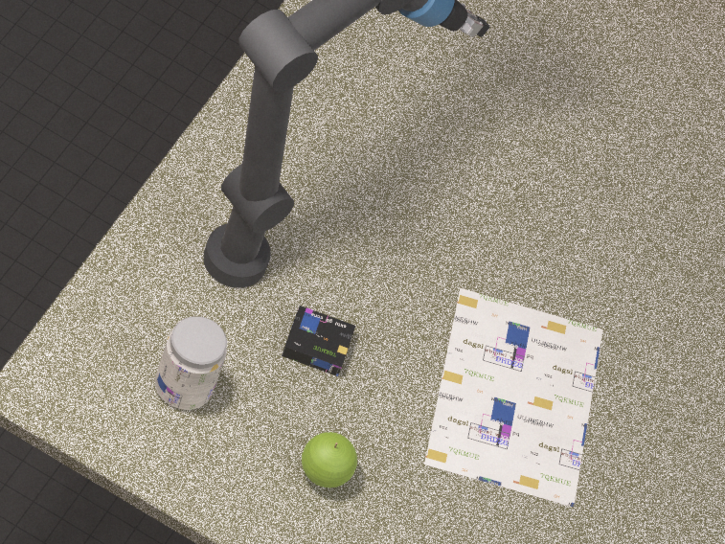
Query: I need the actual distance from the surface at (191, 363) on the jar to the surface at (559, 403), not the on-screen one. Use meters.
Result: 0.55 m
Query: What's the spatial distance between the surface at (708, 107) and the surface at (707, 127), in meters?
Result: 0.04 m
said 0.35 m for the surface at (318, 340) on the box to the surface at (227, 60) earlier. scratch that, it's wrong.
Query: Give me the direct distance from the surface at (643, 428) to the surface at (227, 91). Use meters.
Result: 0.77 m
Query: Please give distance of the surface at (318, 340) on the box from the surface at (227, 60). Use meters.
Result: 1.44 m
